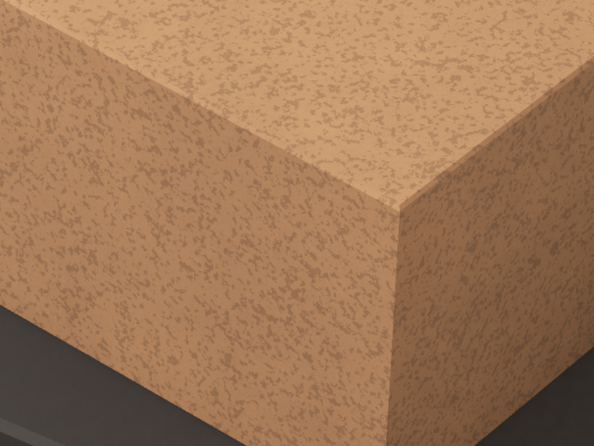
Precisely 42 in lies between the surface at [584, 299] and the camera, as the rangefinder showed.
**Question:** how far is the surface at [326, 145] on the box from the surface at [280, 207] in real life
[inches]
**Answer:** I get 0.7 in.

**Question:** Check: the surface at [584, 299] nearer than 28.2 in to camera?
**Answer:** No.

